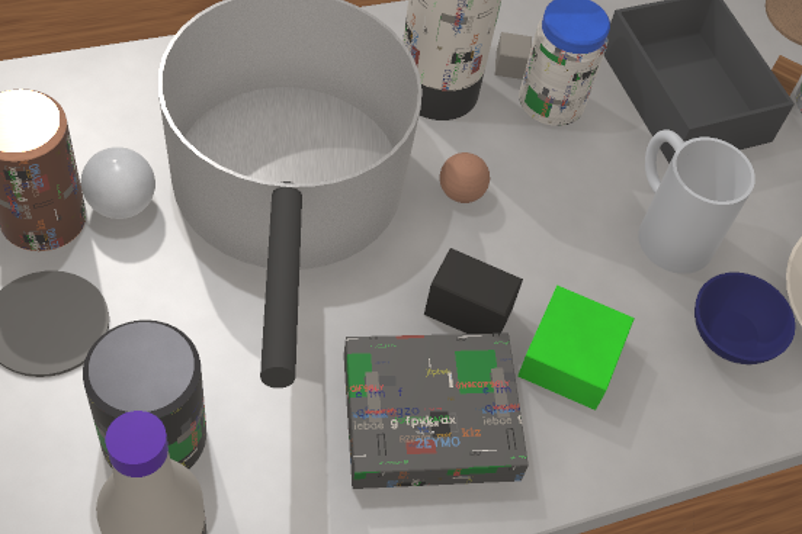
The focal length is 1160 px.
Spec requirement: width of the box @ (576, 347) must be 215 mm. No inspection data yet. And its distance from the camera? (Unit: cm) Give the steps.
Physical size ≈ 6.4 cm
Opposite edges: (537, 331), (615, 364)
Size in the image = √((615 − 537)² + (364 − 331)²) = 85 px
Distance from the camera = focal length × physical size / size in the image = 1160 × 6.4 / 85 = 87.3 cm
